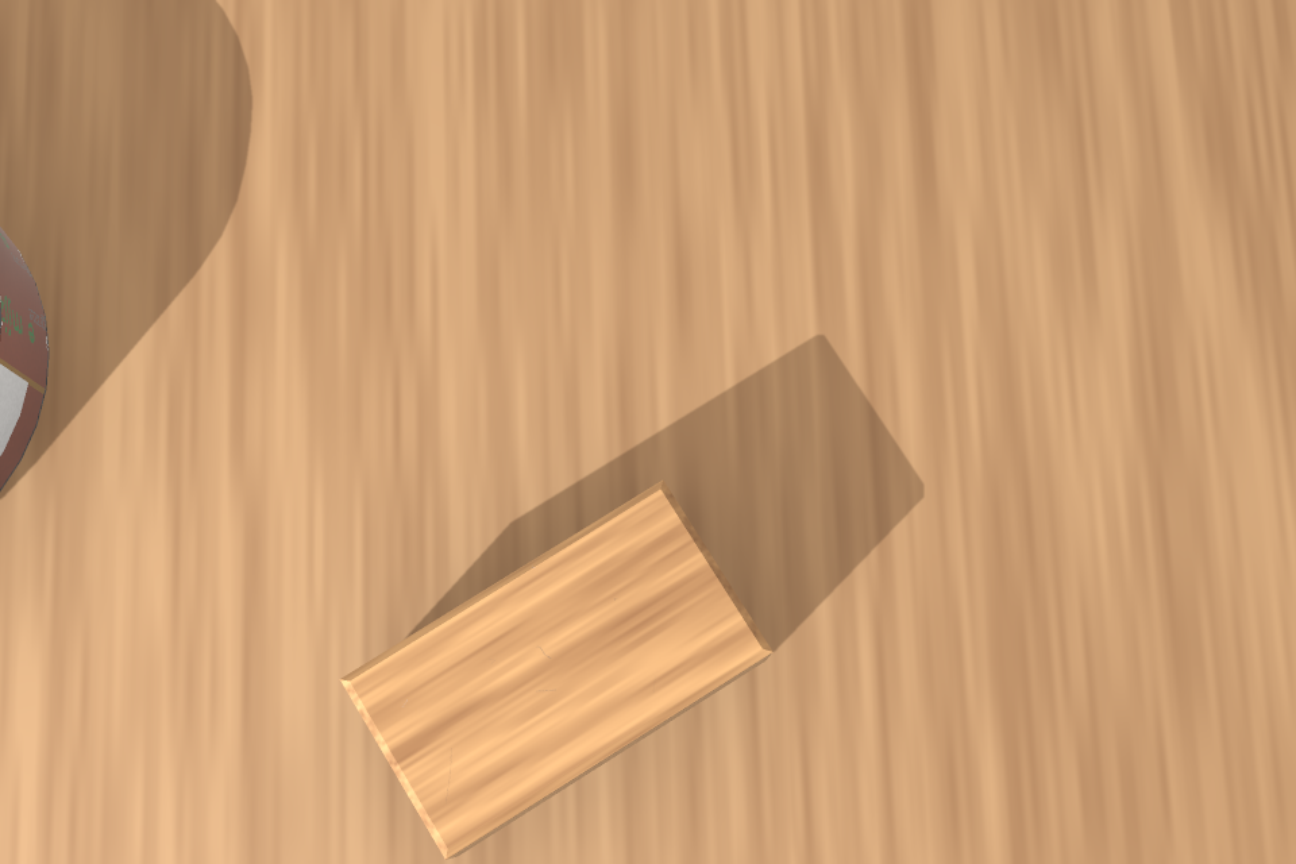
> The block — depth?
12.3 inches
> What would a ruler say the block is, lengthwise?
2.7 inches
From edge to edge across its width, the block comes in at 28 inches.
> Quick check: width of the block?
About 1.5 inches, going by the photo. Is 28 inches a typo?
